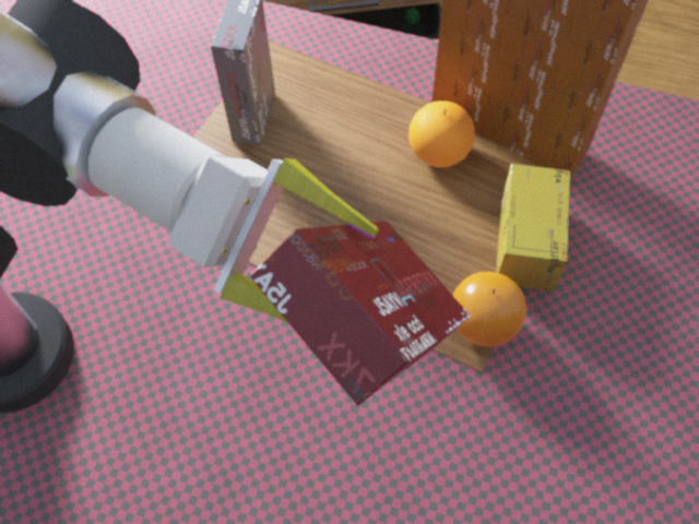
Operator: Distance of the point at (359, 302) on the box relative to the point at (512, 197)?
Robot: 20.4 inches
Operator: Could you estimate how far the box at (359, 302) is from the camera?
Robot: 15.4 inches
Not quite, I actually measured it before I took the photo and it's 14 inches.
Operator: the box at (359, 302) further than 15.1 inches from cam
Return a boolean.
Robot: false
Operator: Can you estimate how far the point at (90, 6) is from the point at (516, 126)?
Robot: 22.9 inches
